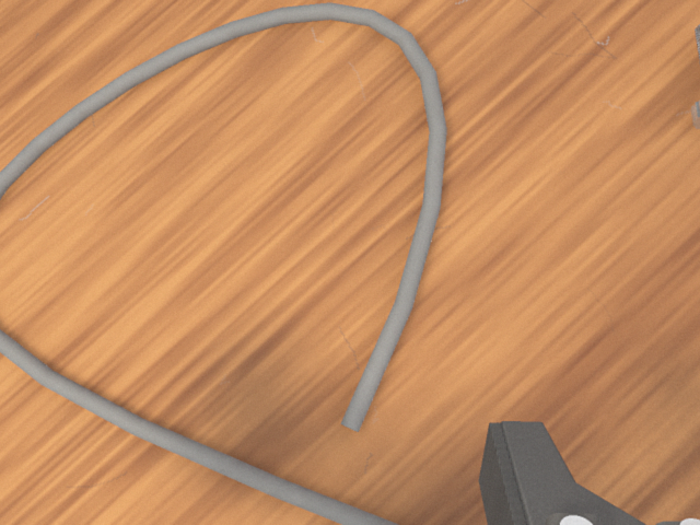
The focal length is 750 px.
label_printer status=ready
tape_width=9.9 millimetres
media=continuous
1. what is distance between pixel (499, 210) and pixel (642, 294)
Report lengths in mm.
49 millimetres
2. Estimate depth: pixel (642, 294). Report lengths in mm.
223 millimetres
